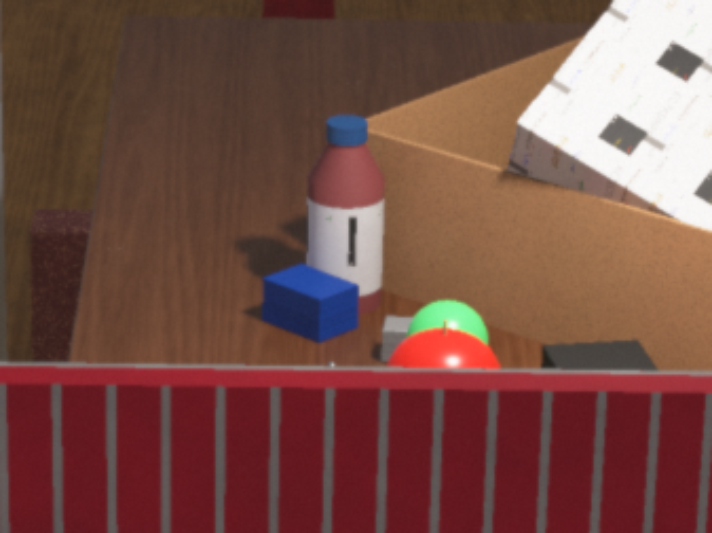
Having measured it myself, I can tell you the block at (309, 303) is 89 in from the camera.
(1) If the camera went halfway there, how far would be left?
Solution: 44.5 in.
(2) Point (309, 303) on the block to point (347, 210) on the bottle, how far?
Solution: 3 in.
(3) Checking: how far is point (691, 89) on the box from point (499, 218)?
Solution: 6.5 in.
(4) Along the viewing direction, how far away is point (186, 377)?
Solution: 47 in.
